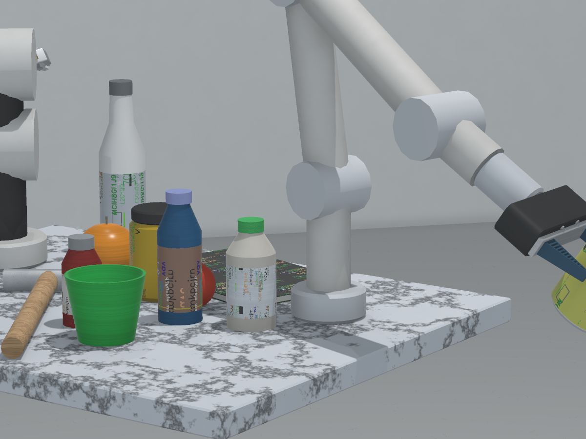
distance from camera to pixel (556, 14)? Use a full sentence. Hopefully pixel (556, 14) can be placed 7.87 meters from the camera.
In camera coordinates, pixel (556, 14) has a depth of 6.44 meters.
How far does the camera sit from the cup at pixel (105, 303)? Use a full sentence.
The depth of the cup at pixel (105, 303) is 2.46 meters.
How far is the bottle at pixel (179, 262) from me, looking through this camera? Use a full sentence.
The scene depth at the bottle at pixel (179, 262) is 2.56 meters.
